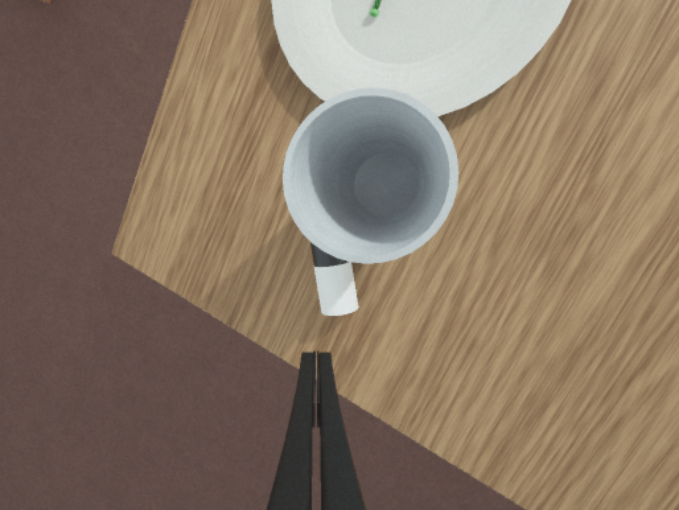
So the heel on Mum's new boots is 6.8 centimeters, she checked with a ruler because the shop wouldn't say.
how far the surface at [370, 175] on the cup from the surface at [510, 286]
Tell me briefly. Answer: Straight-line distance, the surface at [370, 175] on the cup to the surface at [510, 286]: 11.4 centimeters.
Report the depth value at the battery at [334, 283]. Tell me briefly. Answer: Along the camera's viewing axis, the battery at [334, 283] is 23.1 centimeters out.
